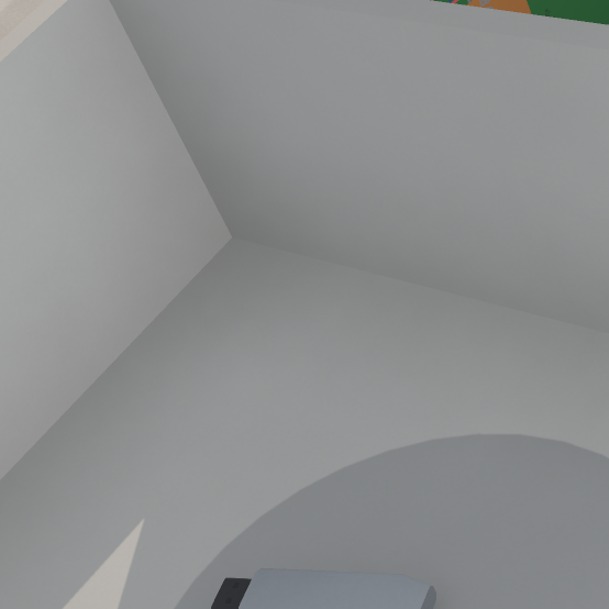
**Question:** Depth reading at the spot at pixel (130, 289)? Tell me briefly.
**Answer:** It's 45.9 centimetres away.

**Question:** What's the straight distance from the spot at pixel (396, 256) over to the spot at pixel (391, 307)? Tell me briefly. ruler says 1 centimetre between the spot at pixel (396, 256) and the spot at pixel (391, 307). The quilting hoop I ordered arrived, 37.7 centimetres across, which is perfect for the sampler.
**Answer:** Straight line: 1 centimetre.

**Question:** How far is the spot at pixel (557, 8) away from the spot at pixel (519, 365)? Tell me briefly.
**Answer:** I get 9.7 centimetres.

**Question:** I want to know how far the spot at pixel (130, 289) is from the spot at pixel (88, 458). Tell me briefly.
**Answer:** 4 centimetres

